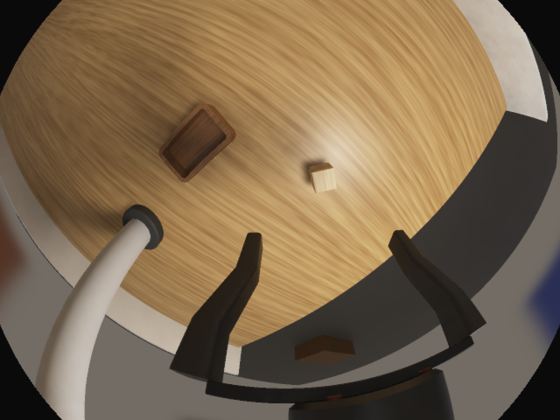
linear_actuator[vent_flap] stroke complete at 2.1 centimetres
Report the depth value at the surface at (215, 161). About 24 centimetres.
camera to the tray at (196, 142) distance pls About 22.3 centimetres.
